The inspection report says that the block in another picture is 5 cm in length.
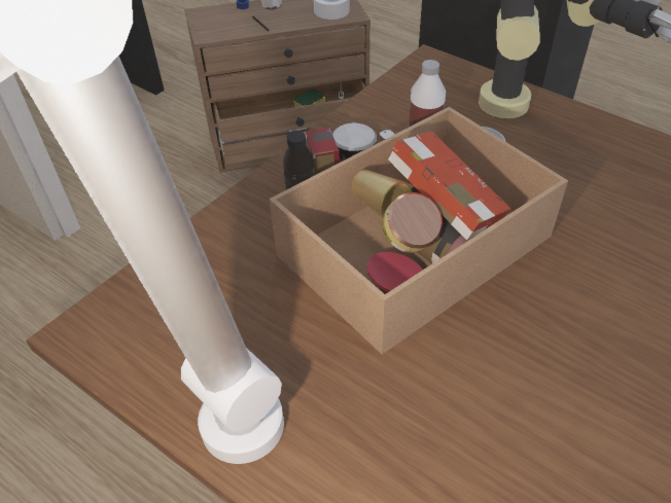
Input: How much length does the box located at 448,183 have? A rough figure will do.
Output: The longest visible dimension of the box located at 448,183 is 19 cm.
